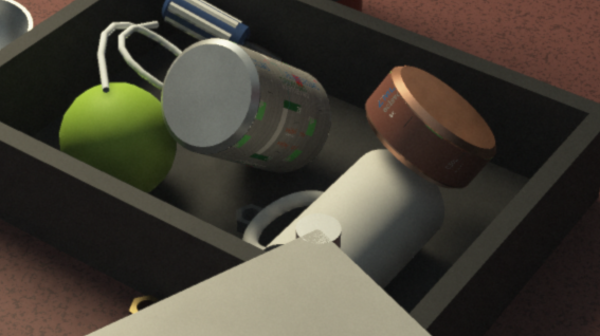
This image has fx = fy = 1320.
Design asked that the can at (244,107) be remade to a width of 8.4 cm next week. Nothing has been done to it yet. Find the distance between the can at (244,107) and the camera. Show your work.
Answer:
Actual span: about 7.0 cm
Edges: (233, 160), (259, 54)
Span in pixels = sqrt((259 - 233)^2 + (160 - 54)^2) = 109 px
Depth = focal length * actual span / span in pixels = 1320 * 7.0 / 109 = 84.8 cm
